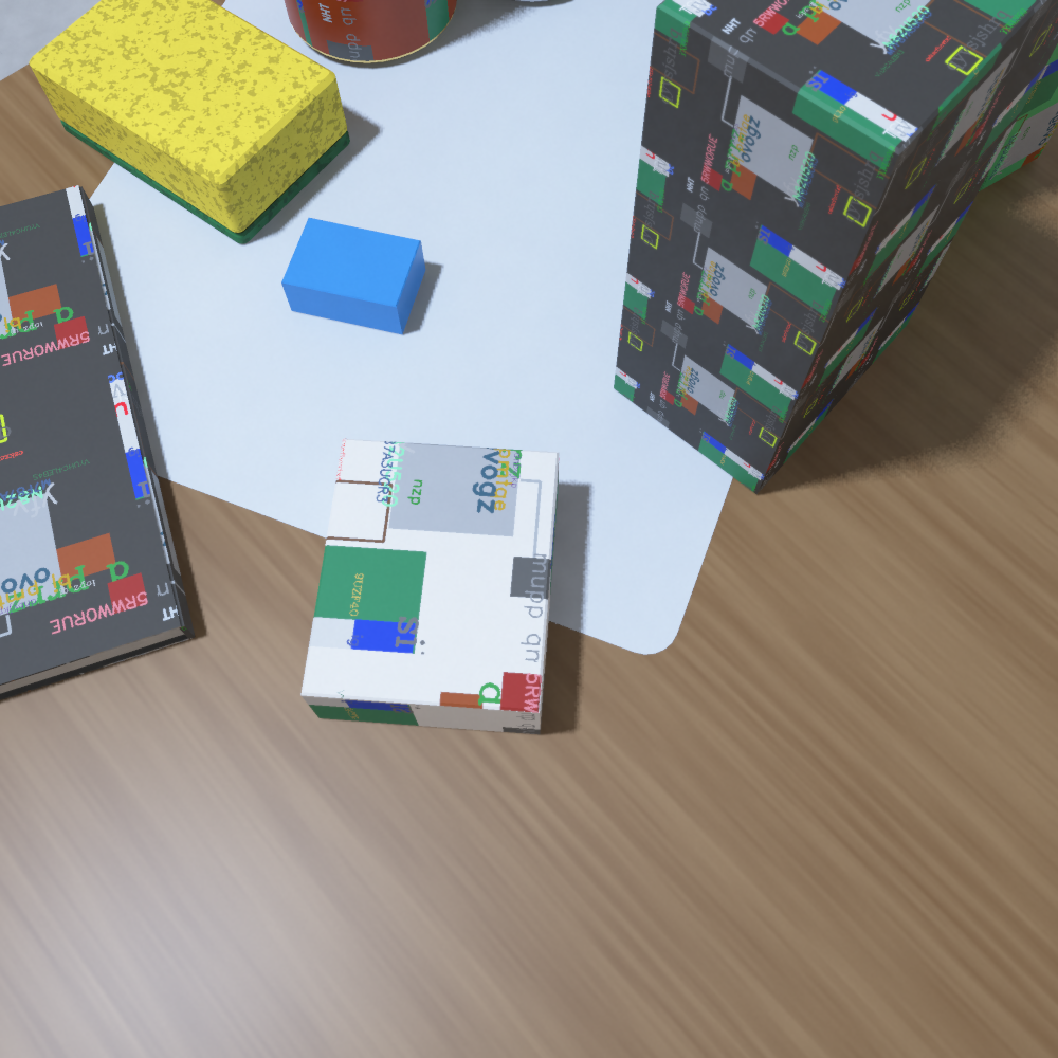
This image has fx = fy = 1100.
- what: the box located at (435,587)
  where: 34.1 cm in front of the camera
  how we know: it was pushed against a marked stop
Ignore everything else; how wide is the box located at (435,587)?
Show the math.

Distance = 34.1 cm (given)
Edge pixels: (321, 576), (549, 593)
Size in pixels = √((549 - 321)² + (593 - 576)²) = 229 px
Physical size = distance × size in pixels / focal length = 34.1 × 229 / 1100 = 7.1 cm
